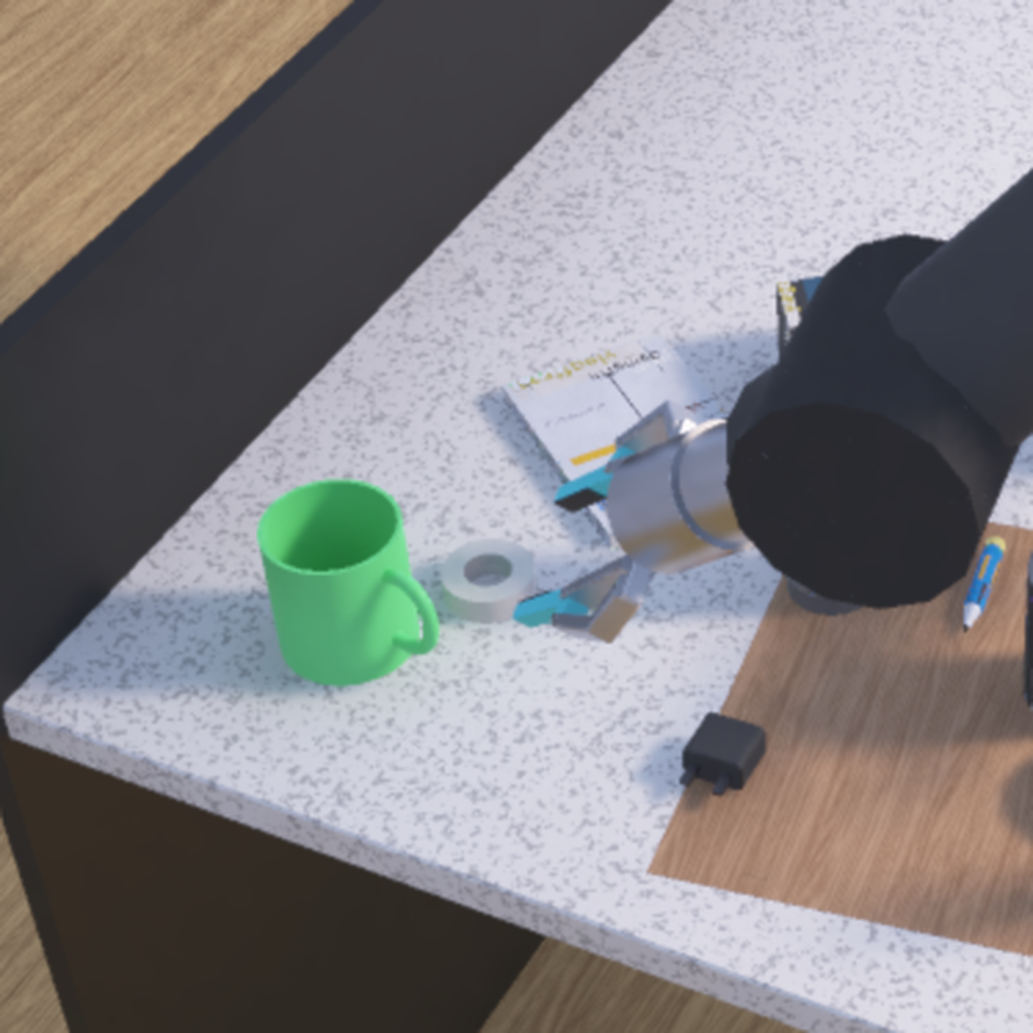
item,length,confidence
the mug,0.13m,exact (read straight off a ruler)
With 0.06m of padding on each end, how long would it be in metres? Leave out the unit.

0.25

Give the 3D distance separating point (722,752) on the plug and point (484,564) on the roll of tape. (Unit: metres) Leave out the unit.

0.25

